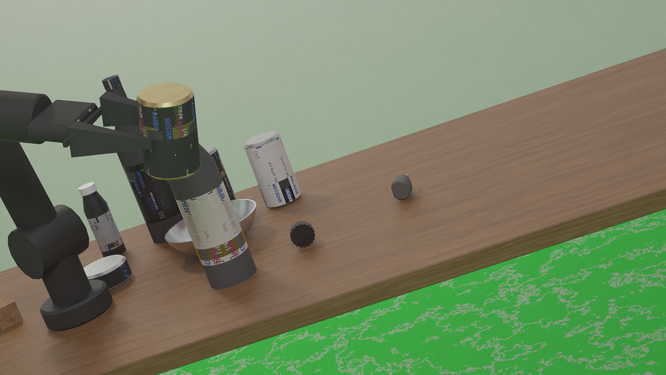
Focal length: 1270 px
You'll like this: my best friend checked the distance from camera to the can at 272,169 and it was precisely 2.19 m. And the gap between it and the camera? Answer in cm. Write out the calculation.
Depth ~ 219.0 cm (from the question)
There's nothing to calculate: the depth is 219.0 cm.
